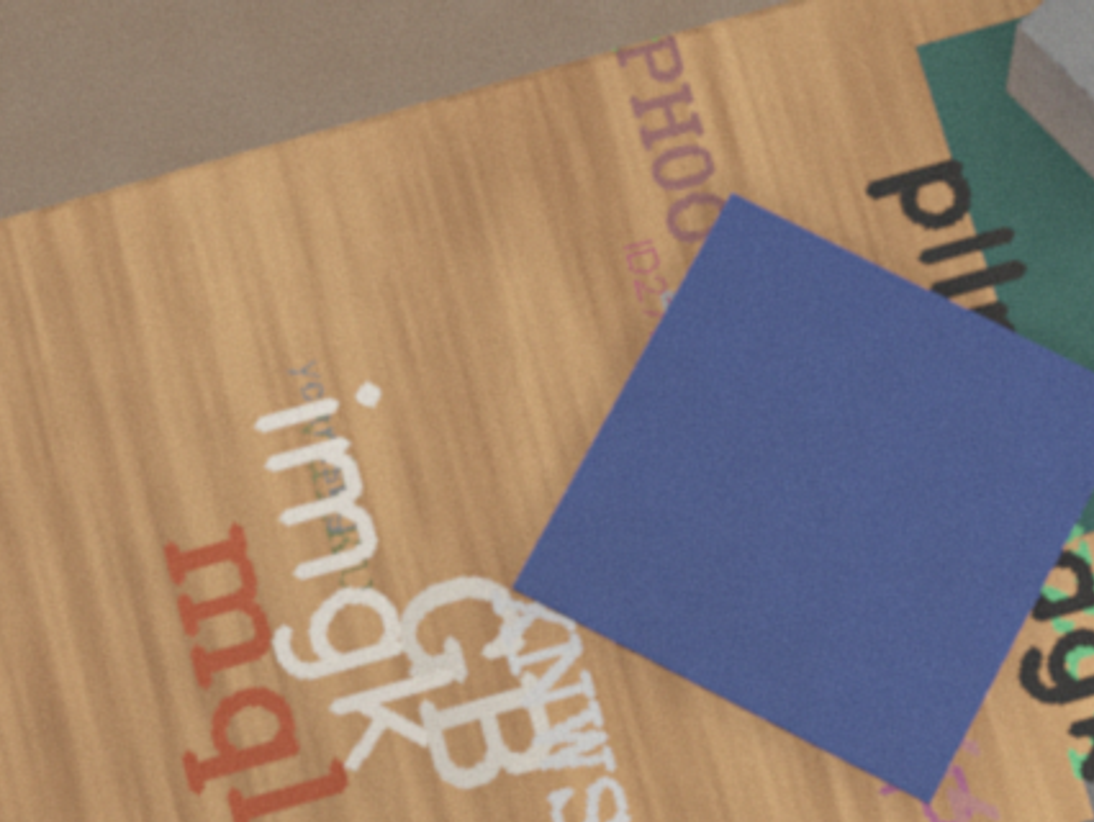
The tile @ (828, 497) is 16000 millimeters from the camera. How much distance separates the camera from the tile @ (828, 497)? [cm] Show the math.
16000 millimeters can't be right, so I'll go by the picture.
Physical span ≈ 7.8 cm
Opposite edges: (623, 388), (1034, 600)
Span in the image = √((1034 - 623)² + (600 - 388)²) = 462 px
Focal length ≈ 3160 px
Distance from the camera = focal length × physical span / span in the image = 3160 × 7.8 / 462 = 53.4 cm
